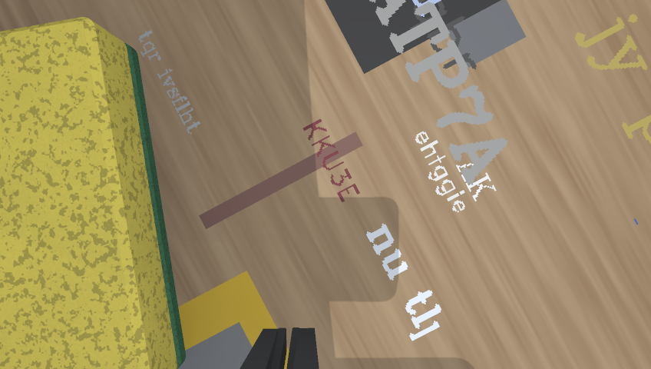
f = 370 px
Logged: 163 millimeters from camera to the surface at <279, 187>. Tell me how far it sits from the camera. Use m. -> 0.163
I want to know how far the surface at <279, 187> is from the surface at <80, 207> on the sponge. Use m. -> 0.074
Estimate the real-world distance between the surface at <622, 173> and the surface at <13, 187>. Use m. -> 0.24
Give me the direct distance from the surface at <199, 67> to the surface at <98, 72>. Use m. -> 0.042
